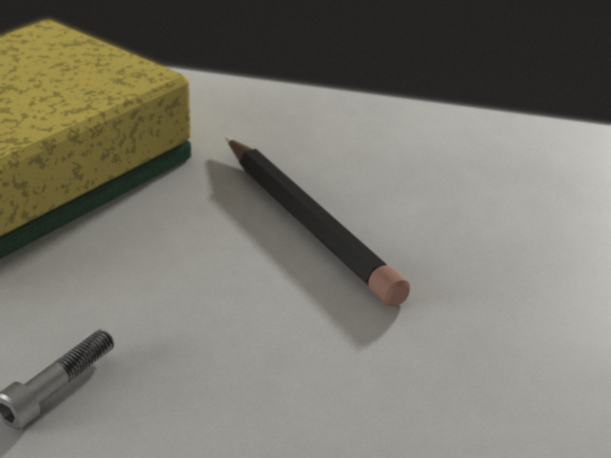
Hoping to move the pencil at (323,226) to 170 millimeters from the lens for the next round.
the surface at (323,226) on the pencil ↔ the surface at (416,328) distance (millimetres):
43
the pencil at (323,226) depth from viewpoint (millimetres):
302
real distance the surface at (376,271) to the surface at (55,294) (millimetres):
83
